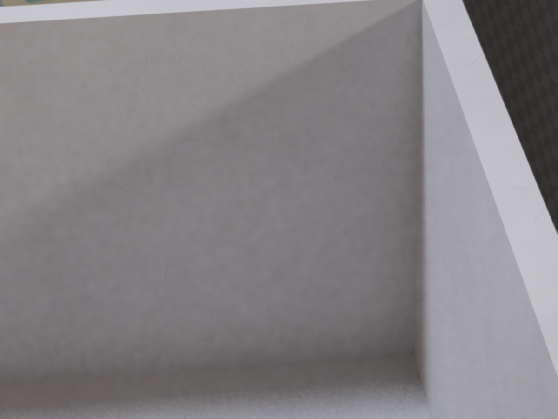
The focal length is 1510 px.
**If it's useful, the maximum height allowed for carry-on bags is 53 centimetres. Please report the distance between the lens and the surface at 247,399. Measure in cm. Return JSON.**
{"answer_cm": 62.7}

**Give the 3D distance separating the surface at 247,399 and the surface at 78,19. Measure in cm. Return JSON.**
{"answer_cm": 17.6}

